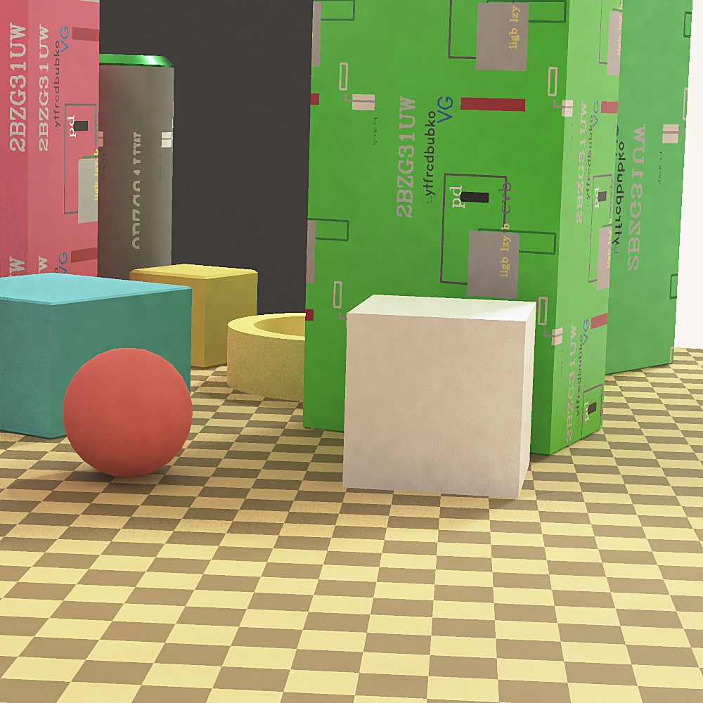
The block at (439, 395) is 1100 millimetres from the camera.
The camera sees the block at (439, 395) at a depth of 1100 millimetres.
